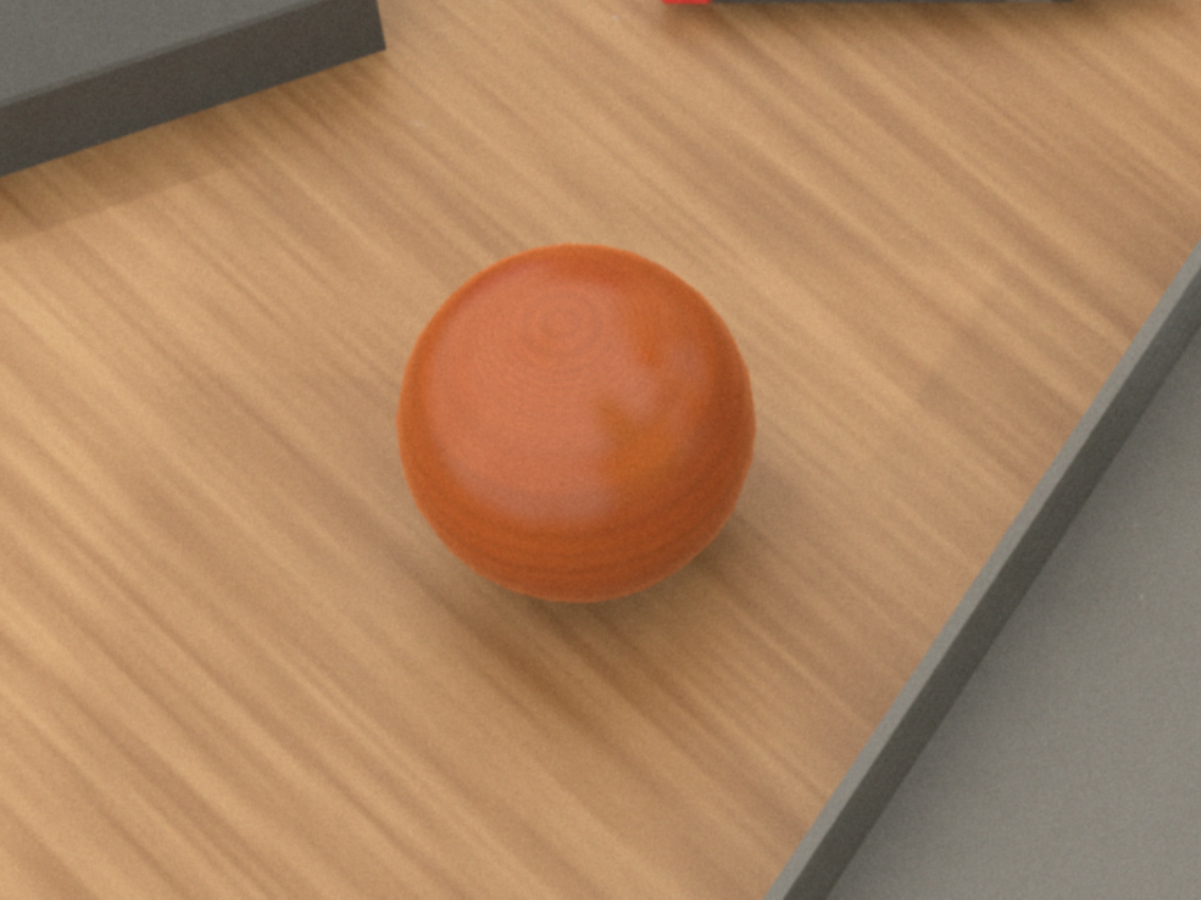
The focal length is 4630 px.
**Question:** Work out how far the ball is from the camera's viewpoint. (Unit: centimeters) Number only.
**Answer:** 70.4

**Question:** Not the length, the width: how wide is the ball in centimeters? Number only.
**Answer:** 5.6

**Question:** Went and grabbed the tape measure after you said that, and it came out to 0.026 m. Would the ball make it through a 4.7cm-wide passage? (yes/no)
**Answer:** yes

